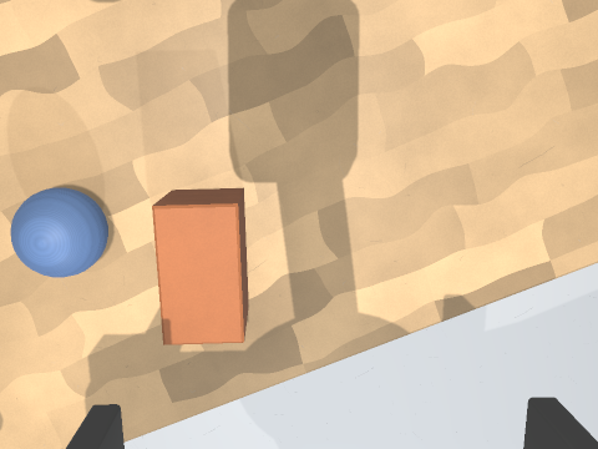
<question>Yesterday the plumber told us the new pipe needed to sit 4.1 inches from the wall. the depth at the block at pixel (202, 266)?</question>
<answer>Roughly 8.7 inches</answer>
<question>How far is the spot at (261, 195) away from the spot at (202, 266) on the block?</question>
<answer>Roughly 2.3 inches</answer>
